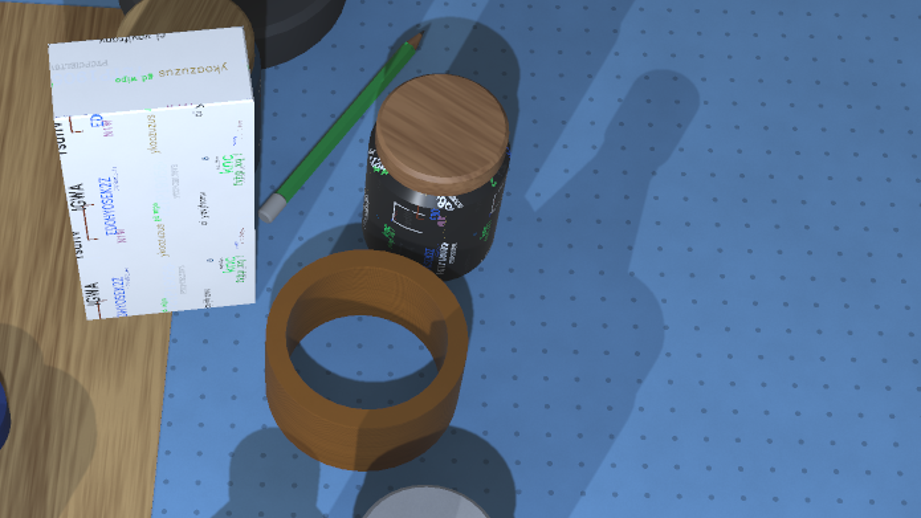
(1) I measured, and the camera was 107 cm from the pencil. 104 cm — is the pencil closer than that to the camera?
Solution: No.
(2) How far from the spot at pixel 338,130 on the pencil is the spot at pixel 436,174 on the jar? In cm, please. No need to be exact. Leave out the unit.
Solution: 14
